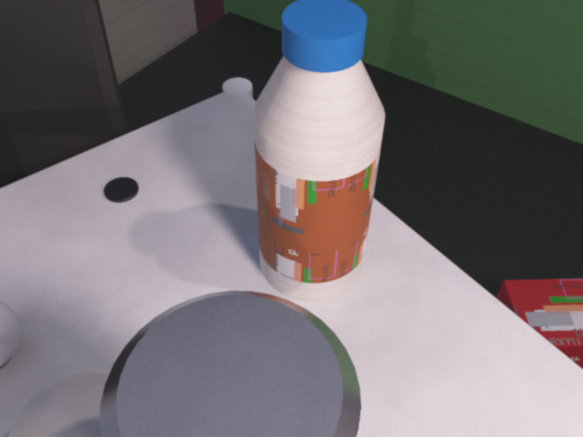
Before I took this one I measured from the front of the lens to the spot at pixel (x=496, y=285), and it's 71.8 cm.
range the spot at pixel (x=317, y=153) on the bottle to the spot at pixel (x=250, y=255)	10.3 cm
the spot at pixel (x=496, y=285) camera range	71.8 cm
